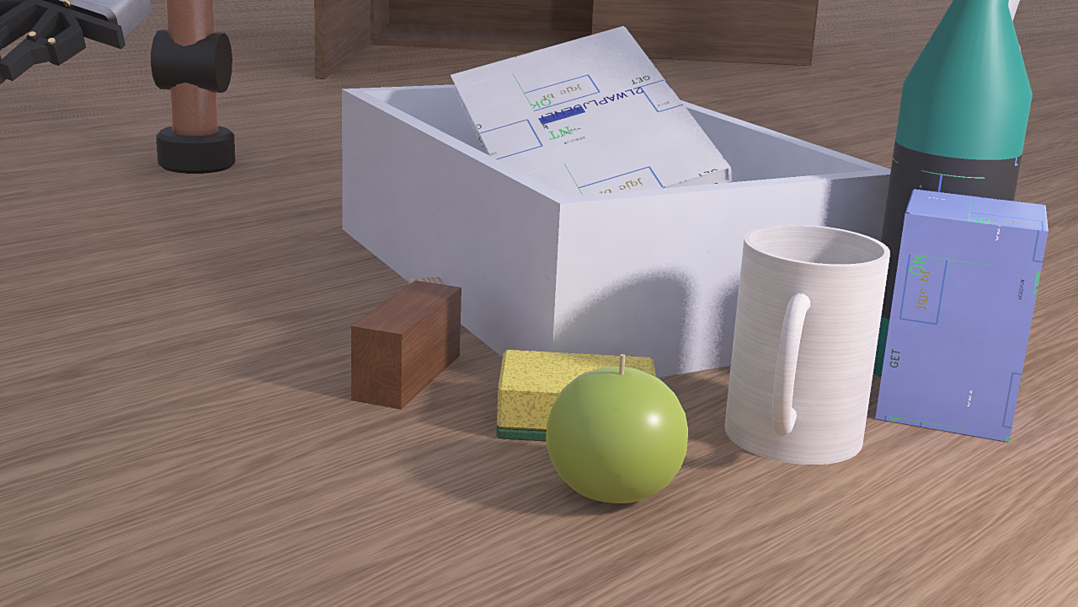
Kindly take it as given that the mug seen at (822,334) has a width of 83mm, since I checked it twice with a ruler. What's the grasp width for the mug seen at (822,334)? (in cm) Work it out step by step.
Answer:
Real span = 8.3 cm (your figure)
Answer: 8.3 cm
